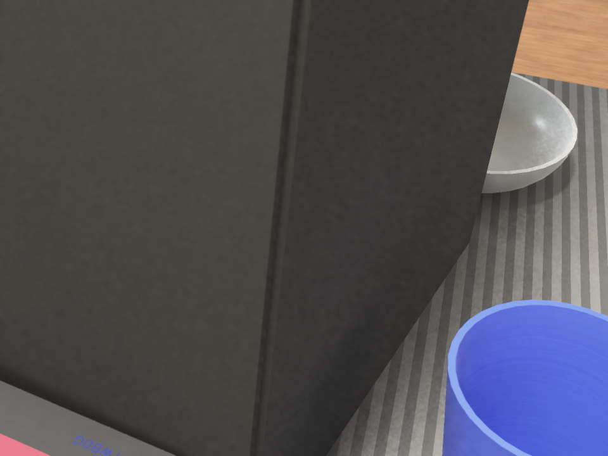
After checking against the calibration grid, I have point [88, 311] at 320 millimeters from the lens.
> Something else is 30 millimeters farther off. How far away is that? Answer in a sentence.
It works out to 350 millimeters.
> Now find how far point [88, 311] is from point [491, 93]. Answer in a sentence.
It comes to 196 millimeters.
